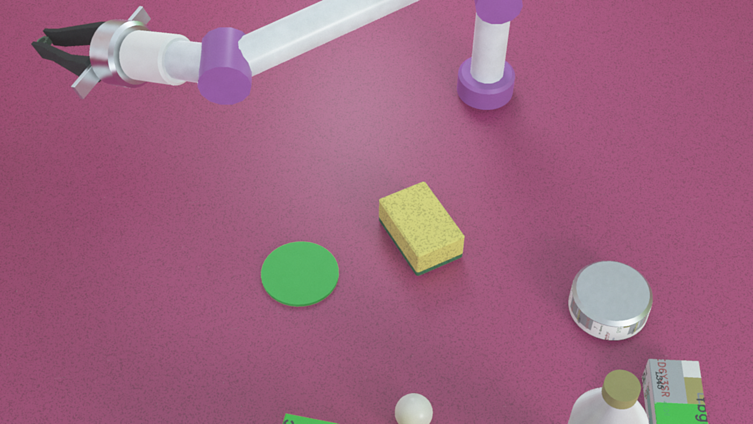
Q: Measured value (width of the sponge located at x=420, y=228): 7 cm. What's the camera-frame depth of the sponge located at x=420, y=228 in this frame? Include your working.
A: Physical size ~ 7.0 cm (as stated)
Edges: (395, 245), (446, 210)
Size in pixels = sqrt((446 - 395)**2 + (245 - 210)**2) = 62 px
Focal length ~ 1110 px
Depth = focal length * physical size / size in pixels = 1110 * 7.0 / 62 = 125.3 cm
